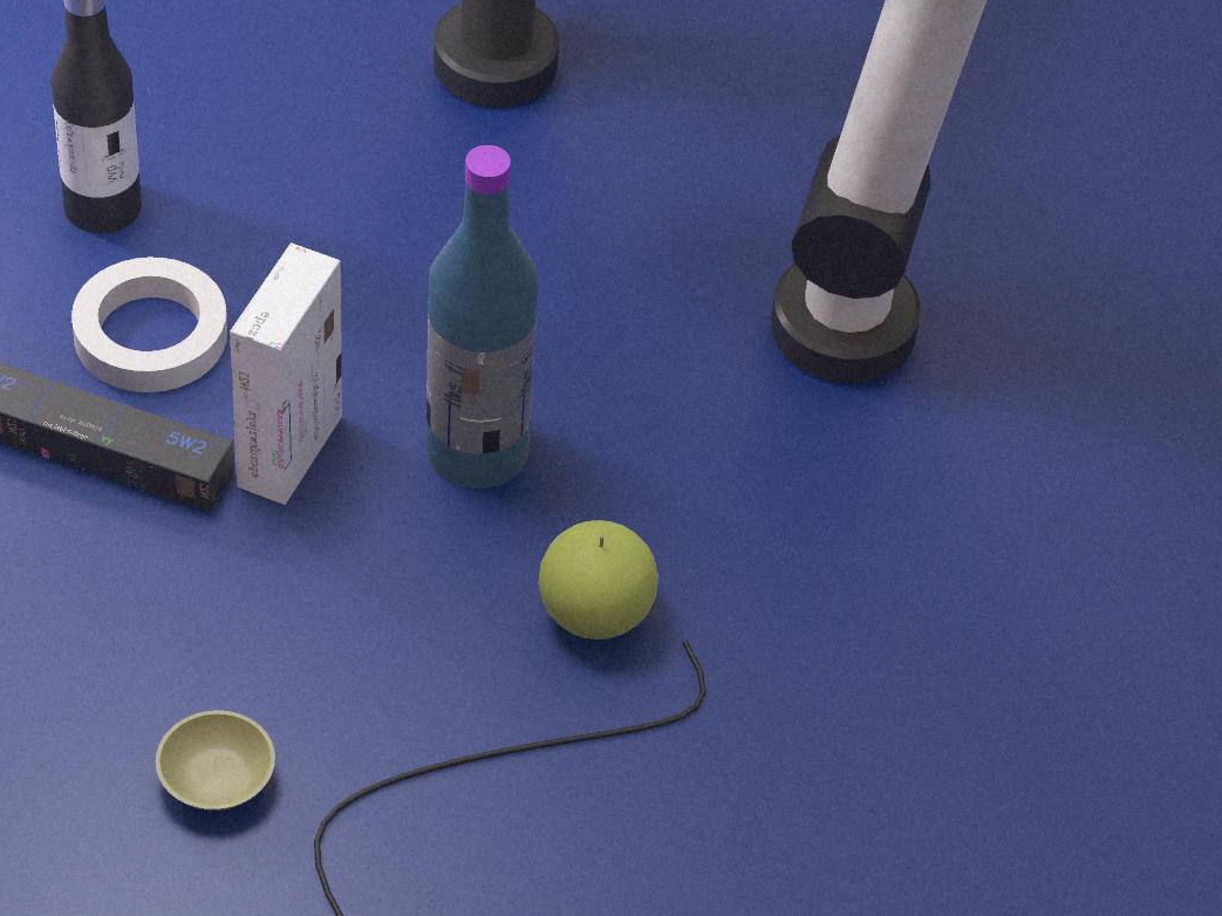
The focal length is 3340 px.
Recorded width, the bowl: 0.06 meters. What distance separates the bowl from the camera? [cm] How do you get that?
Real size = 6.0 cm (from the question)
Opposite edges: (156, 760), (274, 760)
Size in the image = 274 − 156 = 118 px
Distance from the camera = focal length × real size / size in the image = 3340 × 6.0 / 118 = 169.8 cm
